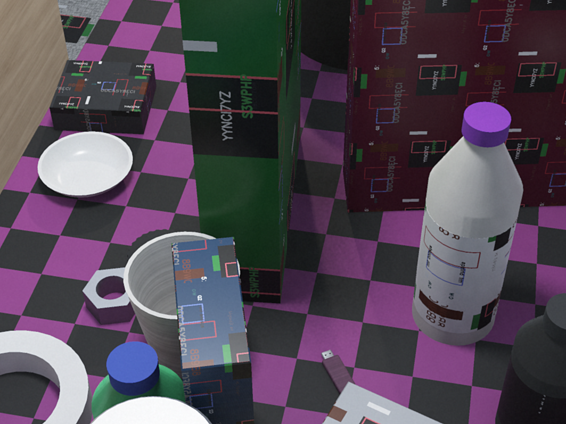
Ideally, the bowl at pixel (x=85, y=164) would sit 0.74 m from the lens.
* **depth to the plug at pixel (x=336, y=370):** 0.757 m
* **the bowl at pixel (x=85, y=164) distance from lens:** 0.917 m
